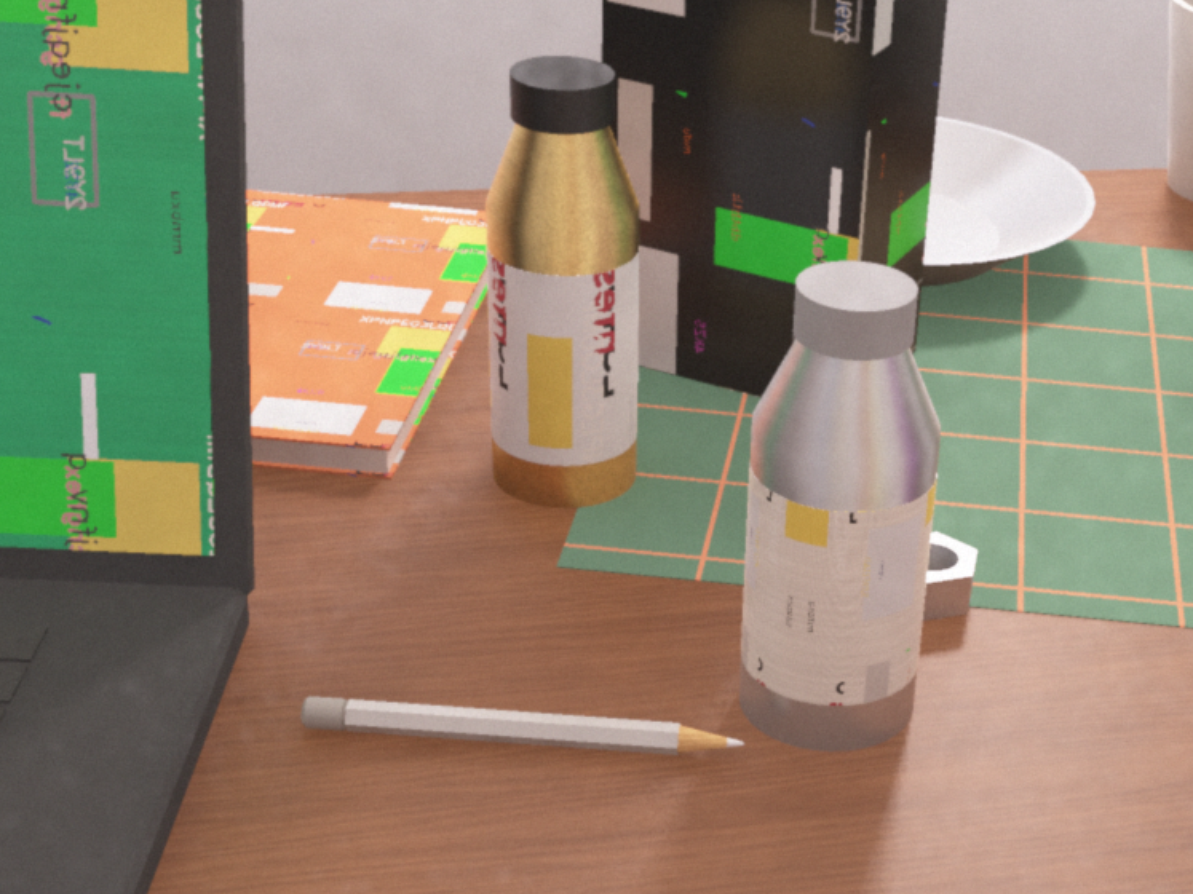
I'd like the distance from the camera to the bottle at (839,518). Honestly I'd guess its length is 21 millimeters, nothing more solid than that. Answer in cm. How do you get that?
True span ≈ 12.9 cm
Endpoints: (827, 751), (856, 262)
Span in the image = √((856 − 827)² + (751 − 262)²) = 490 px
Focal length ≈ 2180 px
Depth = focal length × true span / span in the image = 2180 × 12.9 / 490 = 57.4 cm
